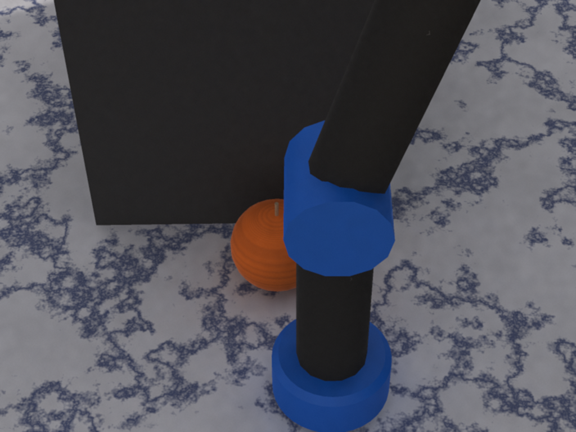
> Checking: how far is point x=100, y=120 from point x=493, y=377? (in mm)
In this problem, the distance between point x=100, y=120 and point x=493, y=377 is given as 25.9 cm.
259 millimeters
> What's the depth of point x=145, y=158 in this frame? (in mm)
Approximately 636 millimeters
